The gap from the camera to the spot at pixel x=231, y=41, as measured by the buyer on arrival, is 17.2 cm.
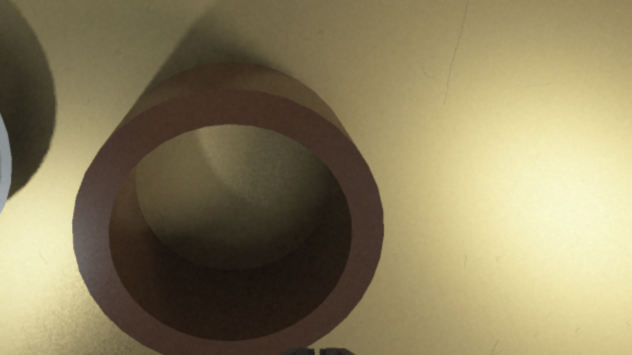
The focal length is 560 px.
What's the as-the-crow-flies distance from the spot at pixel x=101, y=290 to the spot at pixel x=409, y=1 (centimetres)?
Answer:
Approximately 12.4 cm
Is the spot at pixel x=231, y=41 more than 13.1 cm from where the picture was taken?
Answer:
Yes
